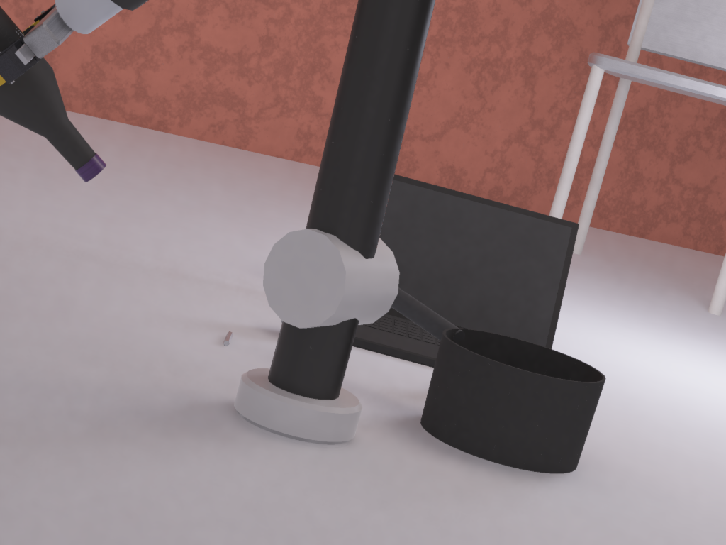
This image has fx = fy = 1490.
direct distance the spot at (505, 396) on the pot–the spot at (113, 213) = 1.05 meters.
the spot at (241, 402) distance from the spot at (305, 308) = 0.11 meters.
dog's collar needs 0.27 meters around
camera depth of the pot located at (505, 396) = 1.42 meters.
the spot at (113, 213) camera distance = 2.31 meters.
